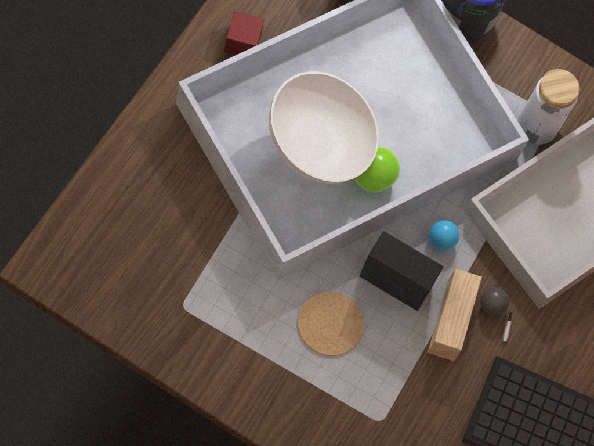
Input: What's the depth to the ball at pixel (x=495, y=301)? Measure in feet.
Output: 8.5 feet.
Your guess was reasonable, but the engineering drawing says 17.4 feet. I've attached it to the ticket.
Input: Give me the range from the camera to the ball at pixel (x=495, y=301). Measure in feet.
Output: 17.4 feet.
